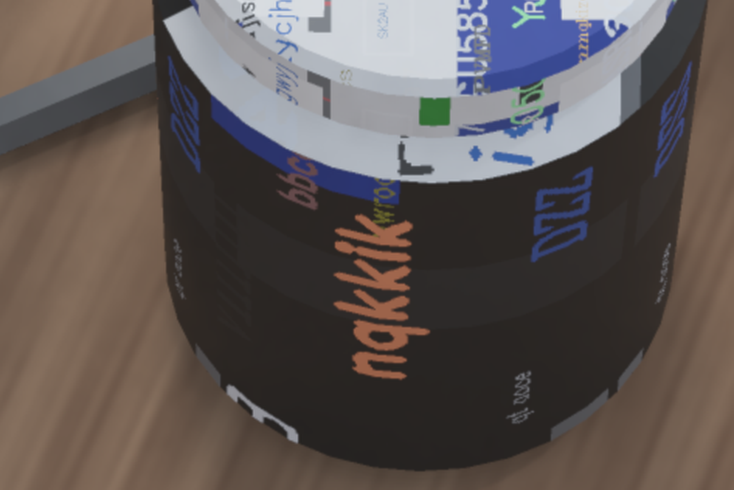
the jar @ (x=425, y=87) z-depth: 27 in.
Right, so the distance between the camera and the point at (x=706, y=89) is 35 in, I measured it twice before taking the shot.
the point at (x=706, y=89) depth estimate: 35 in.
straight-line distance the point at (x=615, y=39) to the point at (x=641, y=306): 4 in.
